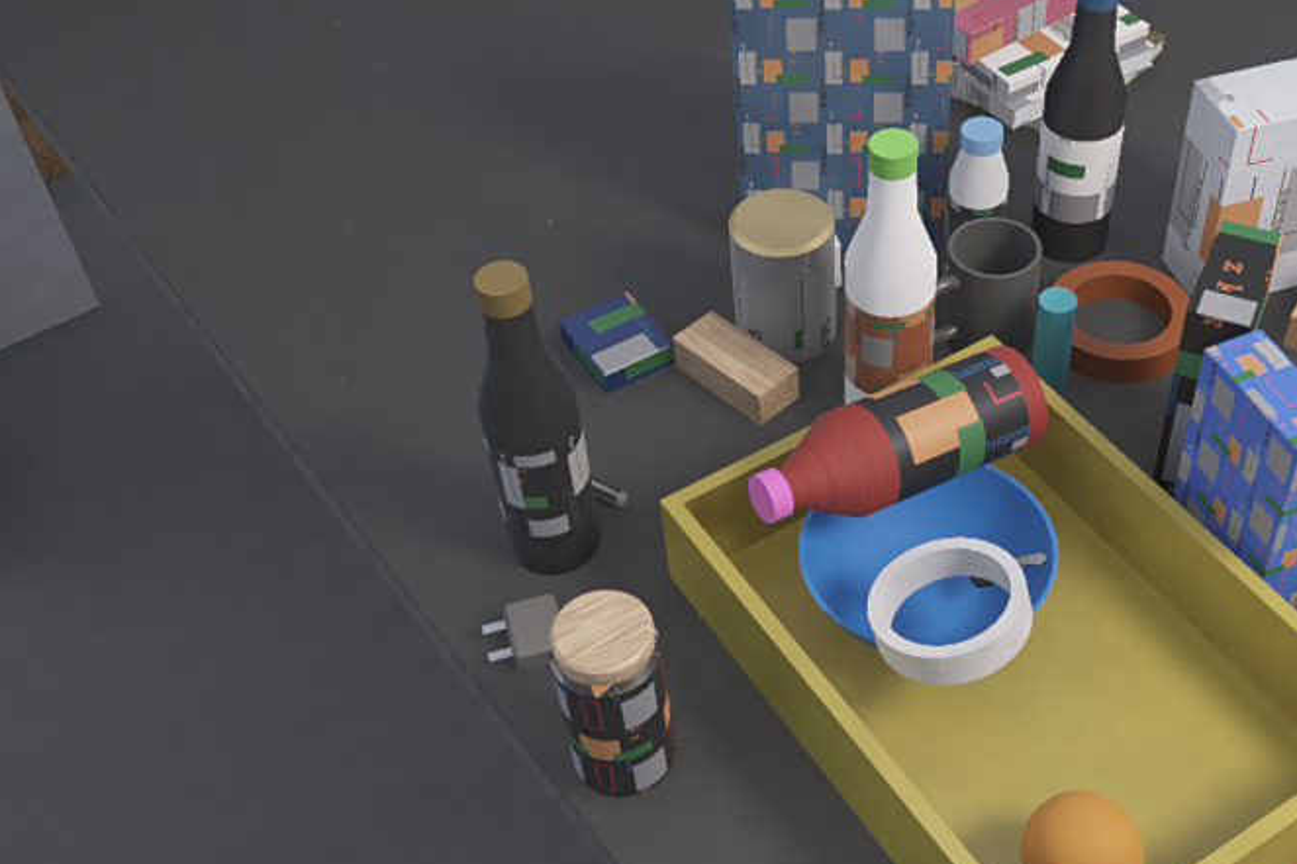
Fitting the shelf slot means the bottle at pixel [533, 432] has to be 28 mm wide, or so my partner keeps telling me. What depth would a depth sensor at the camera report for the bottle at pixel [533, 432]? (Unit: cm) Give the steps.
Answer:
Physical size ~ 5.8 cm
Opposite edges: (480, 426), (576, 409)
Size in pixels = sqrt((576 - 480)**2 + (426 - 409)**2) = 97 px
Focal length ~ 1630 px
Depth = focal length * physical size / size in pixels = 1630 * 5.8 / 97 = 97.5 cm
